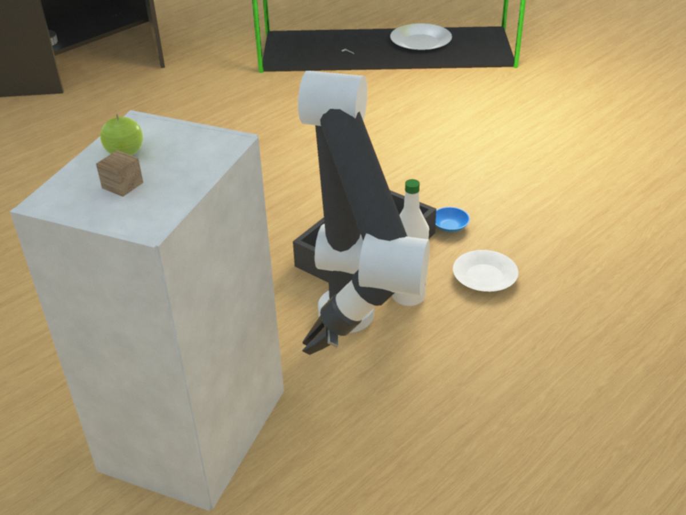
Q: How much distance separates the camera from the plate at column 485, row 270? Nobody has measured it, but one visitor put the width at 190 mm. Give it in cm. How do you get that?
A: Real size ≈ 14.6 cm
Opposite edges: (453, 270), (517, 270)
Size in pixels = 517 - 453 = 64 px
Focal length ≈ 840 px
Distance = focal length · real size / size in pixels = 840 · 14.6 / 64 = 191.6 cm
